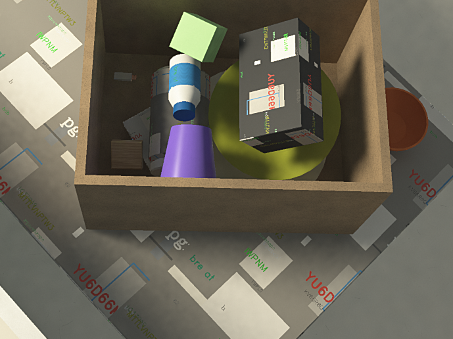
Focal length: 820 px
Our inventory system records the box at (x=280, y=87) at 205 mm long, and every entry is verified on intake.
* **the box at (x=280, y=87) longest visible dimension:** 205 mm.
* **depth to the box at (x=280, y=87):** 1296 mm.
